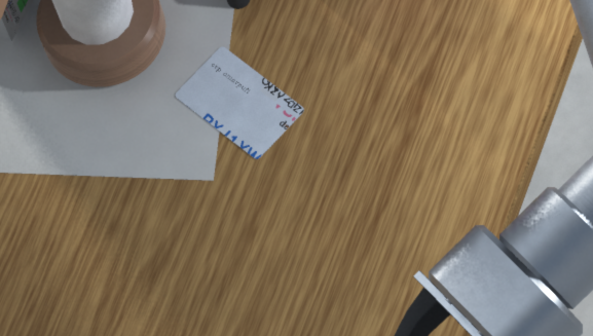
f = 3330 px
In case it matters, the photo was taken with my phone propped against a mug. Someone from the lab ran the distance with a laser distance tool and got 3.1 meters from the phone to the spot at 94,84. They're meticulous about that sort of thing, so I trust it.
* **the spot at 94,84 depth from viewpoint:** 3.1 meters
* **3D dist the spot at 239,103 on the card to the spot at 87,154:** 0.15 meters
